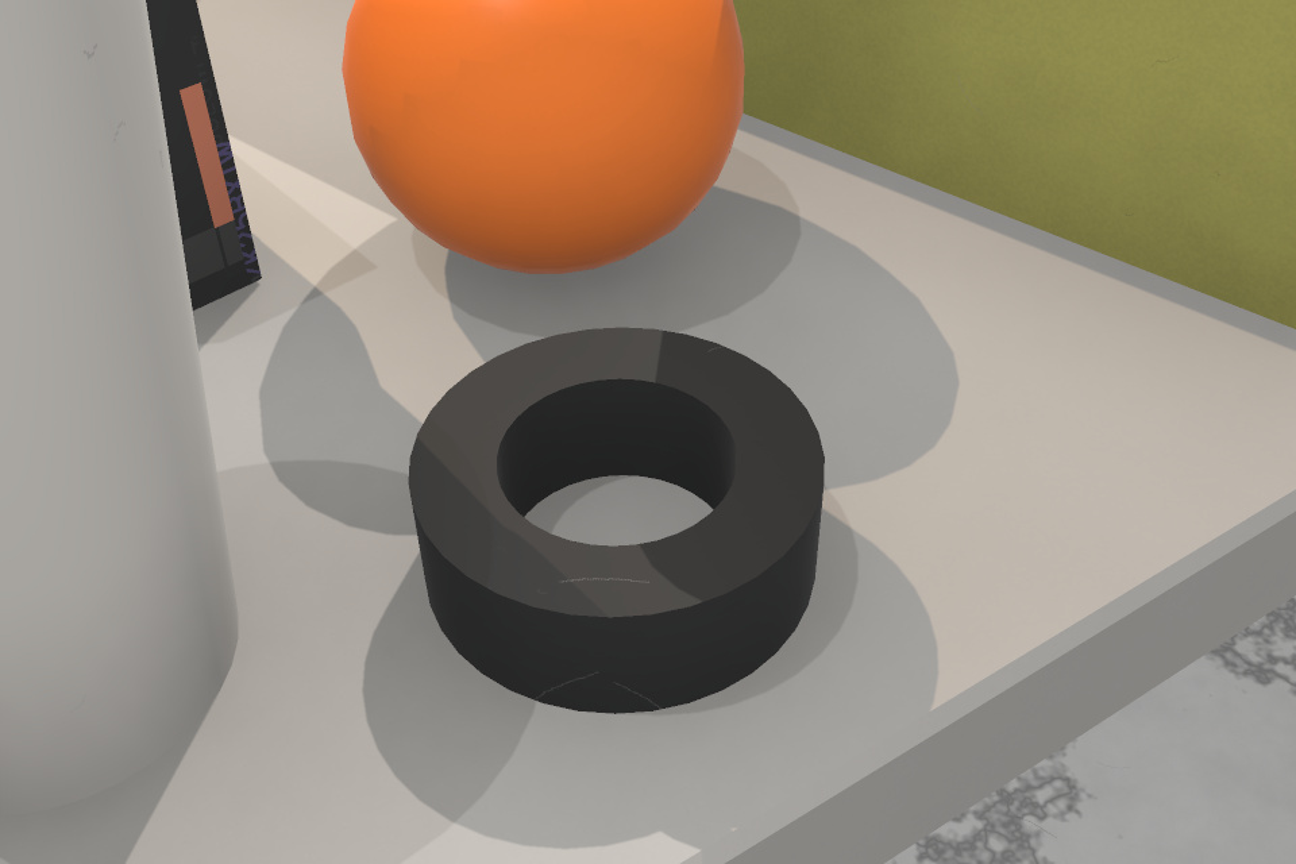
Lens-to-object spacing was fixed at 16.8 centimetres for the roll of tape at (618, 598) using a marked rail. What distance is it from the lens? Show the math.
Depth: about 16.8 cm, as given
No estimate is needed, so the answer is 16.8 cm.
